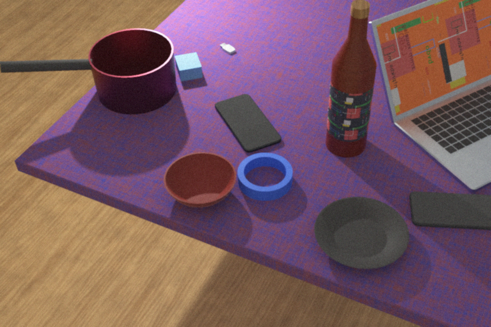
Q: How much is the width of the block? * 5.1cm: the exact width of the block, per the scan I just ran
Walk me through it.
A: True span ≈ 5.1 cm (from the question)
No estimate is needed, so the answer is 5.1 cm.
